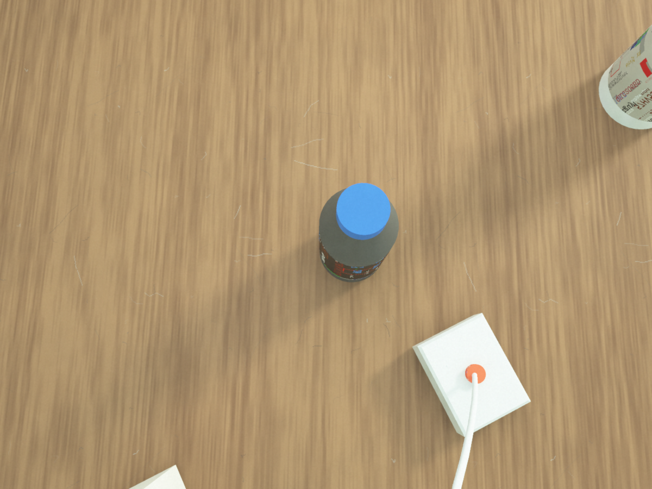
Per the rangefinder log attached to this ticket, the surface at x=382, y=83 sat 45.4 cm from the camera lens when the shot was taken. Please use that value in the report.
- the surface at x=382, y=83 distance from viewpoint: 45.4 cm
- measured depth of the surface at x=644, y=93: 40.6 cm
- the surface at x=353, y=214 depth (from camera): 30.4 cm
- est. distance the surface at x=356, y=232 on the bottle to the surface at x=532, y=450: 22.7 cm
